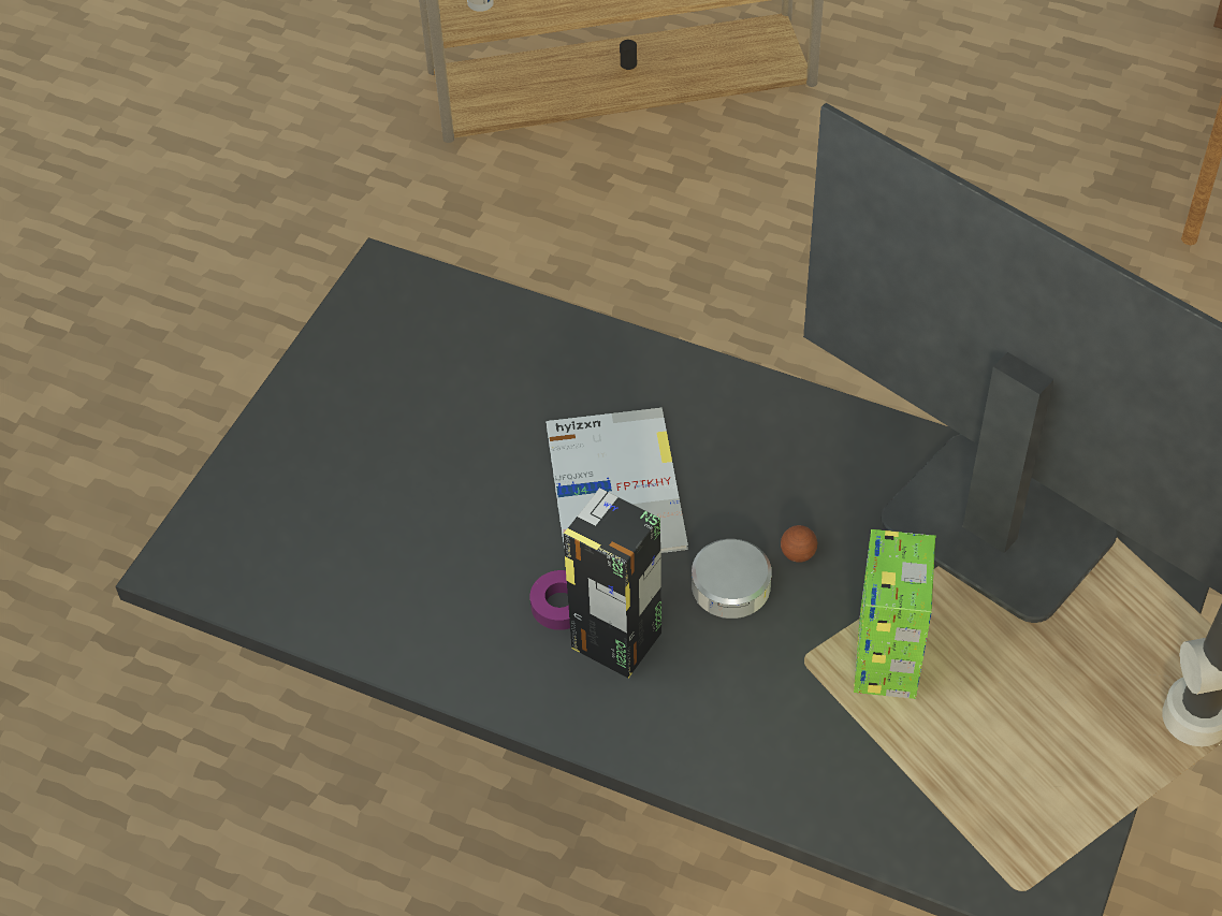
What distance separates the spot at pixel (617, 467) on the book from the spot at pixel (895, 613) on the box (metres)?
about 0.43 m

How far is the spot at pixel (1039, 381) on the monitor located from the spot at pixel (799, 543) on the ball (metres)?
about 0.33 m

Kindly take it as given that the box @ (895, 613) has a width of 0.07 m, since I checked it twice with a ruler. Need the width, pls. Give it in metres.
0.07 m

